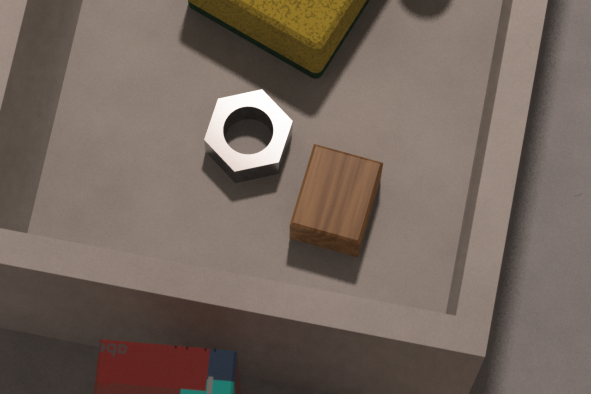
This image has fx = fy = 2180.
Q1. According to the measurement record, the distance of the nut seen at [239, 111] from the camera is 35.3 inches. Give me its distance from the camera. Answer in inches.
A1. 35.3

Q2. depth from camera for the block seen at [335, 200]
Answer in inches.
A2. 34.4

